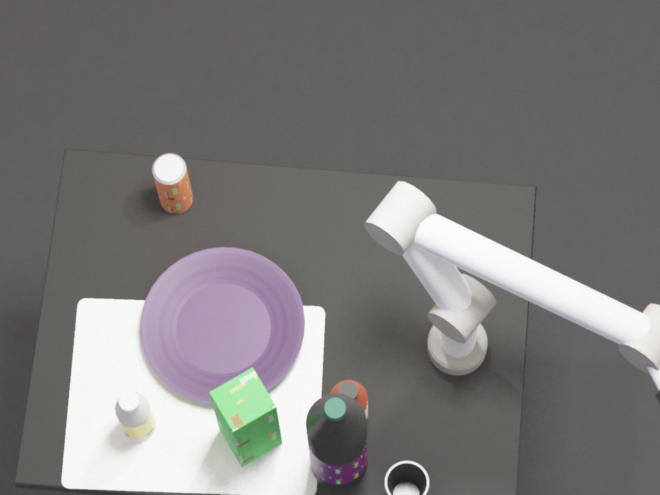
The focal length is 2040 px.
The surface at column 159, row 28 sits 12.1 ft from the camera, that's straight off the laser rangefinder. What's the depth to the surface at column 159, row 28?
12.1 ft
